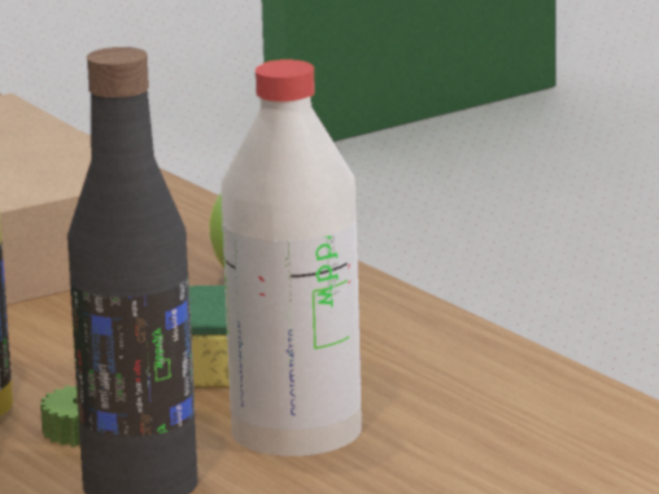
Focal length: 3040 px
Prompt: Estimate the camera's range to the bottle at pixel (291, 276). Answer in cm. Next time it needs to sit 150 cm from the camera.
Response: The depth is 156 cm.

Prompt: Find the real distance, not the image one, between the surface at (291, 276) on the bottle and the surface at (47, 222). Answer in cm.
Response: roughly 29 cm

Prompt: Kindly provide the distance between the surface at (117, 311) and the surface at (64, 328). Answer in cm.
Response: Around 28 cm.

